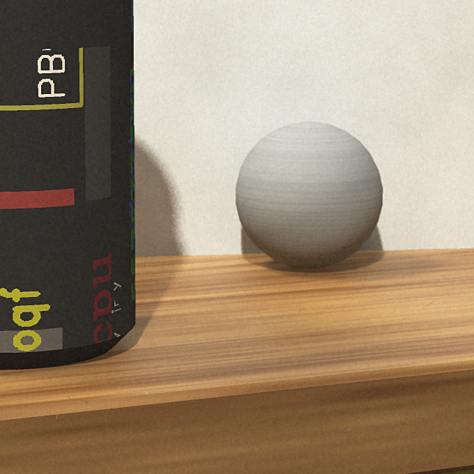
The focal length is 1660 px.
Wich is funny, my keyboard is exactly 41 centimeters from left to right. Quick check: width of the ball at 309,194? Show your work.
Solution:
Distance ~ 55.0 cm
Opposite edges: (235, 194), (382, 194)
Span in the image = 382 - 235 = 147 px
Real span = distance * span in the image / focal length = 55.0 * 147 / 1660 = 4.9 cm
